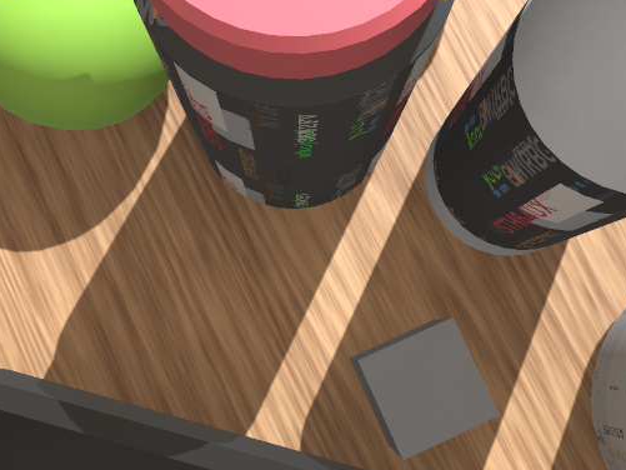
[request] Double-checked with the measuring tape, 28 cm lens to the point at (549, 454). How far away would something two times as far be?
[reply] 56 cm
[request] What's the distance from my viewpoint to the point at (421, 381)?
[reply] about 25 cm
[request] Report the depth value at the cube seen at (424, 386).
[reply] about 25 cm
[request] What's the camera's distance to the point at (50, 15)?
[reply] about 22 cm
